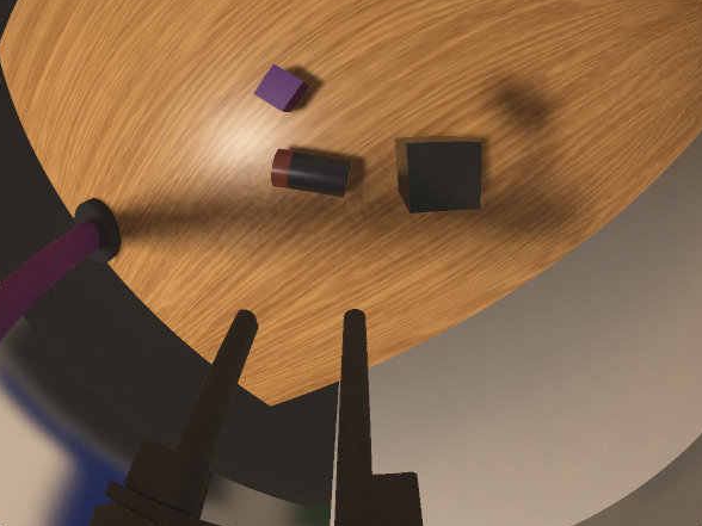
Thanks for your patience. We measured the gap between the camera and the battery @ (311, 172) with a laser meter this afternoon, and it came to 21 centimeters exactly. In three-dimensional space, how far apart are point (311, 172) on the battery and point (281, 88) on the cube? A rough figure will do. 7 centimeters.
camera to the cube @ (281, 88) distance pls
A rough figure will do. 18 centimeters.
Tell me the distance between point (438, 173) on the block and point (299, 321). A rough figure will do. 24 centimeters.
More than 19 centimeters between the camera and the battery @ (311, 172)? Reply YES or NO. YES.
